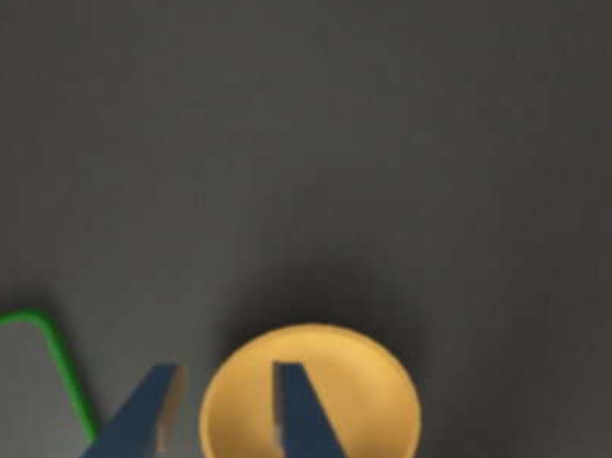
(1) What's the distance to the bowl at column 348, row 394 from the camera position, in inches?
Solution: 8
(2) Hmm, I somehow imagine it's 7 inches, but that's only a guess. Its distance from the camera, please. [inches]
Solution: 8
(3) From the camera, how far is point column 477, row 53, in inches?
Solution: 7
